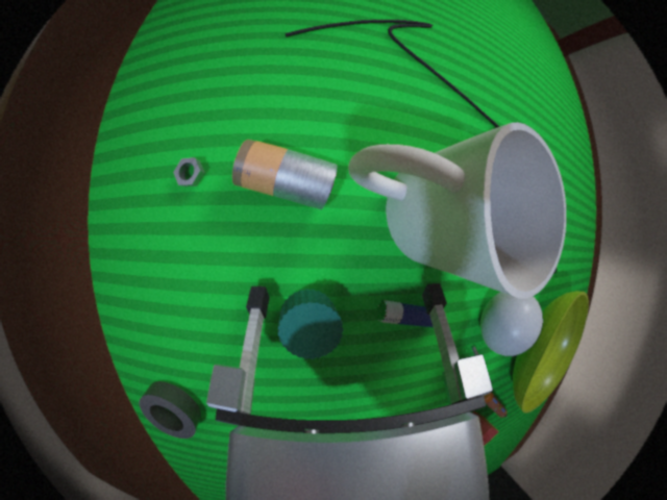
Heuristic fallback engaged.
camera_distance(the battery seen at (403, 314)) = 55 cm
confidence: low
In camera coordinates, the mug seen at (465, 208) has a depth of 7 cm.
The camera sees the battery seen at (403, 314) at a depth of 14 cm.
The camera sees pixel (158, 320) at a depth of 12 cm.
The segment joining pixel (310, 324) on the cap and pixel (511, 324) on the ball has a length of 14 cm.
